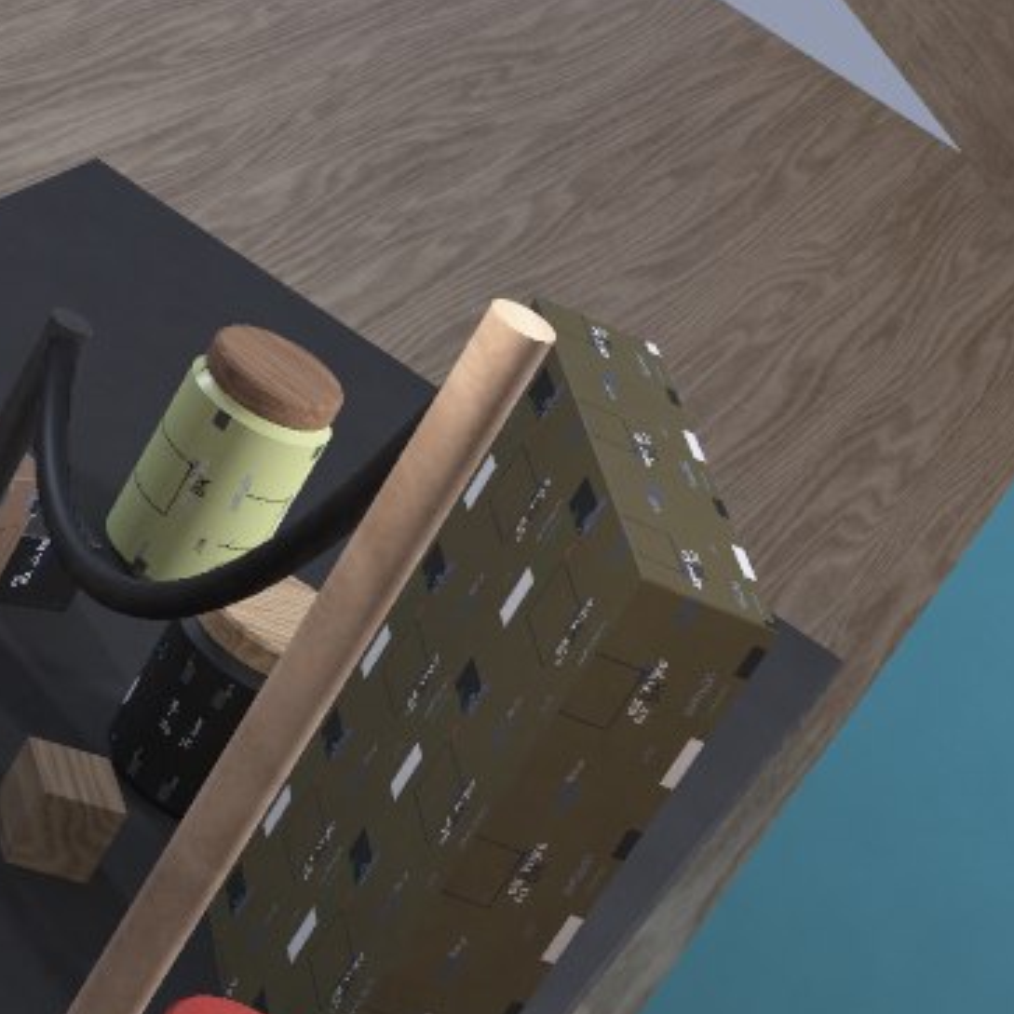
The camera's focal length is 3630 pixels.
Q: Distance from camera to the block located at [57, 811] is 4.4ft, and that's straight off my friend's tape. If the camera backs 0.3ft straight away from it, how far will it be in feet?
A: 4.7ft
